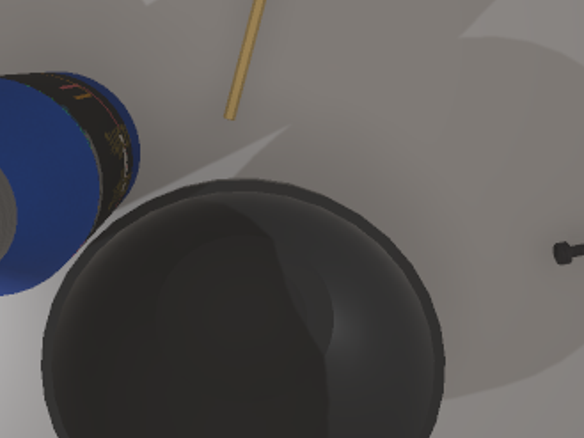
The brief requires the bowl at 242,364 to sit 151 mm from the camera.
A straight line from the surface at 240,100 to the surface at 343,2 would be 44 mm long.
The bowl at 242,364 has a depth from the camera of 242 mm.
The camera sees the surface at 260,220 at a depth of 223 mm.
